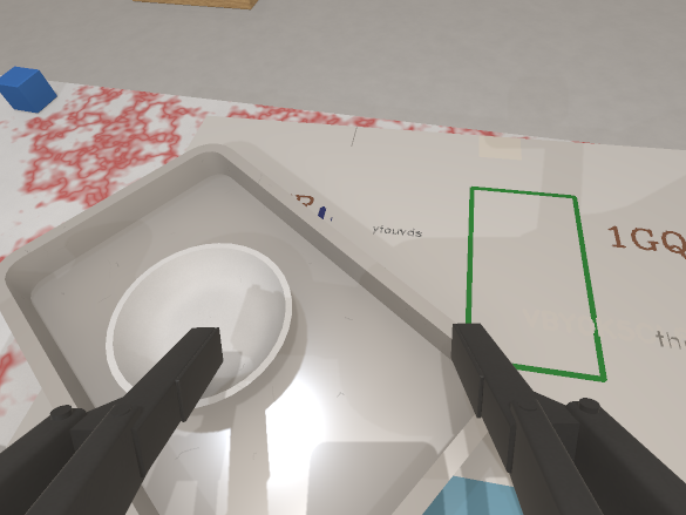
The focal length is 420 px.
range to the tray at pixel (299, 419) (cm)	17
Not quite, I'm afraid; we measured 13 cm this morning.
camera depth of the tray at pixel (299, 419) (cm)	13
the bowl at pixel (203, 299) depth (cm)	16
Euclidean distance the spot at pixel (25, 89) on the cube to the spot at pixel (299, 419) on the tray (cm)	24
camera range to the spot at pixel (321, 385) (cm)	14
